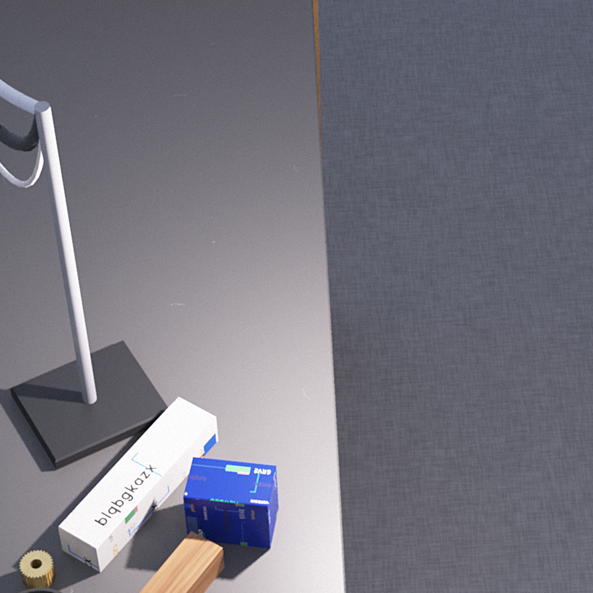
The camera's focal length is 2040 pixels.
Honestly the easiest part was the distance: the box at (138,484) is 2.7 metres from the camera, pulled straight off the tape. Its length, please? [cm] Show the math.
Distance = 270.0 cm (as stated)
Edges: (73, 556), (203, 410)
Size in the image = sqrt((203 - 73)^2 + (556 - 410)^2) = 195 px
True size = distance * size in the image / focal length = 270.0 * 195 / 2040 = 25.8 cm
